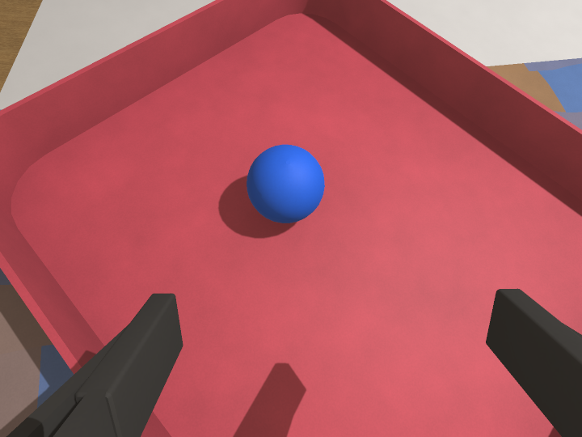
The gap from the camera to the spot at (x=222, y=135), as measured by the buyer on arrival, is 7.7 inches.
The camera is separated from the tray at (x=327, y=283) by 6.5 inches.
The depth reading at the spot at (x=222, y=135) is 7.7 inches.
